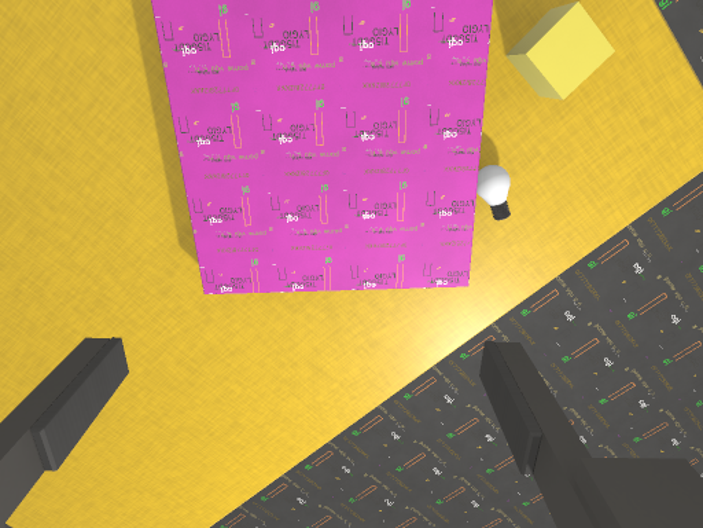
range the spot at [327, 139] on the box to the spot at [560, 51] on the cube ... 14.1 cm
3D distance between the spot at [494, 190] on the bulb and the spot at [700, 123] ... 14.8 cm
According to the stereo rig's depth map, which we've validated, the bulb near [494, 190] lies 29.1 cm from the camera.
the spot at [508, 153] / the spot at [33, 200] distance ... 33.2 cm
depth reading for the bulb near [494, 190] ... 29.1 cm
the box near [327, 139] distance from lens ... 27.4 cm
